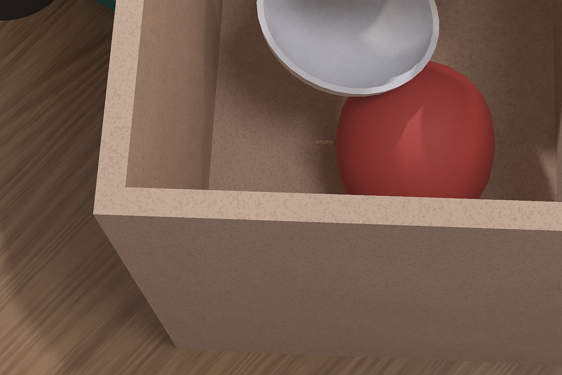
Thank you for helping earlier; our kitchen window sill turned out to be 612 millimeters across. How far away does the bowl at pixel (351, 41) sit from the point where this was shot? Roughly 586 millimeters
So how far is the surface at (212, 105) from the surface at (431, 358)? Roughly 174 millimeters
